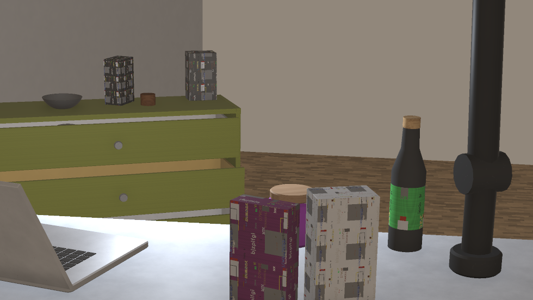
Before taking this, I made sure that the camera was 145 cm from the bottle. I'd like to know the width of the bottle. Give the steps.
Depth: about 145.0 cm (as stated)
Opposite edges: (391, 182), (425, 184)
Size in pixels = sqrt((425 - 391)^2 + (184 - 182)^2) = 34 px
Focal length: about 990 px
True size = depth * size in pixels / focal length = 145.0 * 34 / 990 = 5.0 cm
